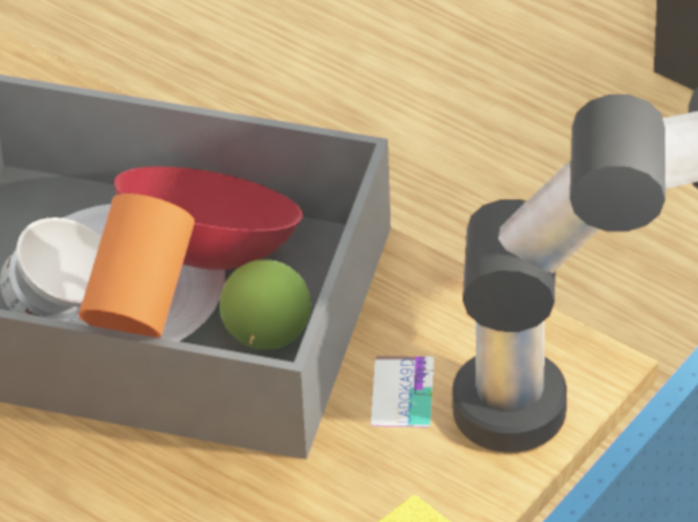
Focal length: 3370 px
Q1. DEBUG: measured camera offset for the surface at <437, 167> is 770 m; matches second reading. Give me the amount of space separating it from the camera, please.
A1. It looks closer to 4.28 m, so I'd double-check that 770 m.

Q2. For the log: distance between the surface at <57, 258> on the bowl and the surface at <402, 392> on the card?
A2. Roughly 0.34 m

